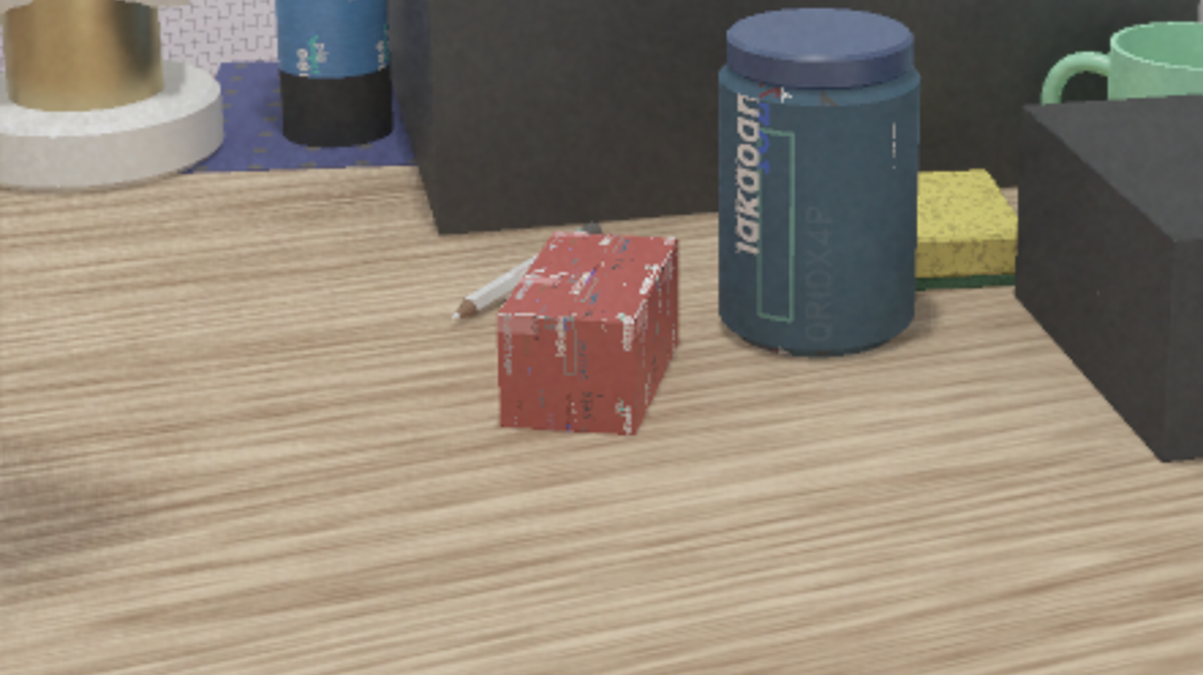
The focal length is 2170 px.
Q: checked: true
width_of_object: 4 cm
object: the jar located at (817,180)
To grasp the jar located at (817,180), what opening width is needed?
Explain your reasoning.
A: Real size = 4.0 cm (your figure)
Answer: 4.0 cm
